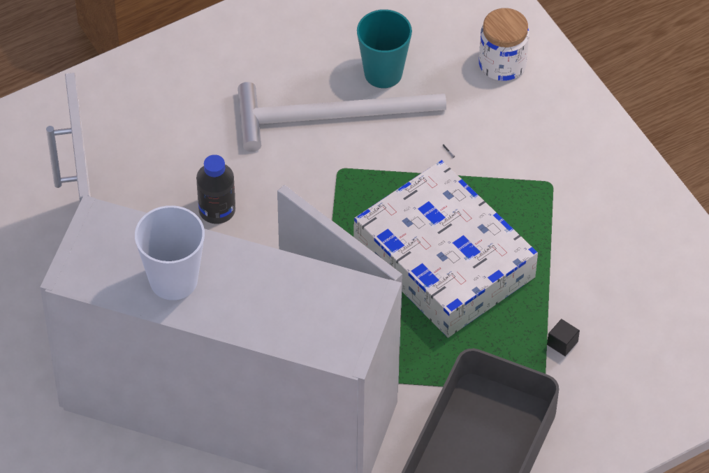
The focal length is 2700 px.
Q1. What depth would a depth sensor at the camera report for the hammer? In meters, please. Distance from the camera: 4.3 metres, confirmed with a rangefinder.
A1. 4.3 metres

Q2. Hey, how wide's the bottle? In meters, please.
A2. around 0.06 metres

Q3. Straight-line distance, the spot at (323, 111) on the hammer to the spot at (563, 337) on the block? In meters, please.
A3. around 0.56 metres

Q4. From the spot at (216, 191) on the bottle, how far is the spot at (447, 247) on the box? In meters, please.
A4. around 0.37 metres

